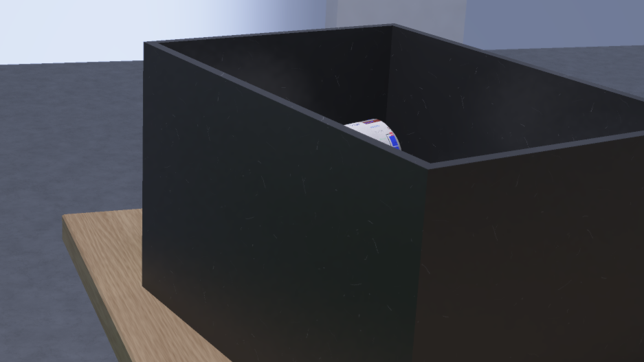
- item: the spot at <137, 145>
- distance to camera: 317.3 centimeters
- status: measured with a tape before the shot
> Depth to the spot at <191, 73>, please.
66.7 centimeters
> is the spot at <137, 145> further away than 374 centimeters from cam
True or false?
False
